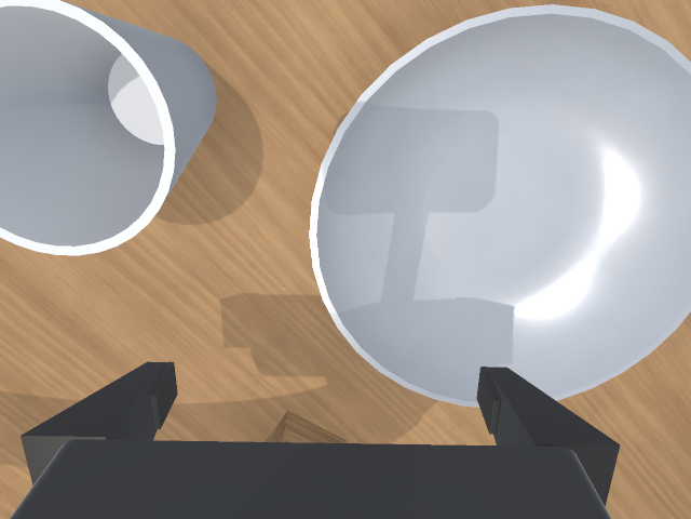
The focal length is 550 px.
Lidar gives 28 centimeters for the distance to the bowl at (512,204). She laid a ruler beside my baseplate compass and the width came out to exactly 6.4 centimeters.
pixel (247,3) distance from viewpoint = 25 centimeters
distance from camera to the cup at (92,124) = 24 centimeters
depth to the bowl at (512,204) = 28 centimeters
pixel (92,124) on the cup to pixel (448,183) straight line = 17 centimeters
